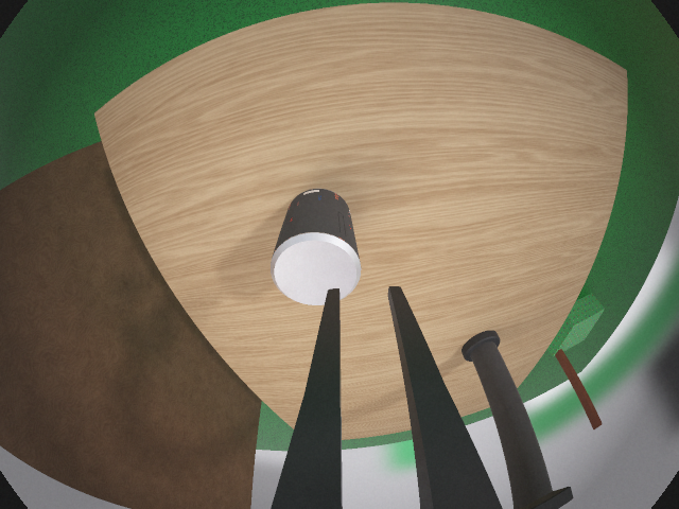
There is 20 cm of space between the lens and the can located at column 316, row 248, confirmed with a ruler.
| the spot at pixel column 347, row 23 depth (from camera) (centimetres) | 18.6 |
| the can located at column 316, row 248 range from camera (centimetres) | 20 |
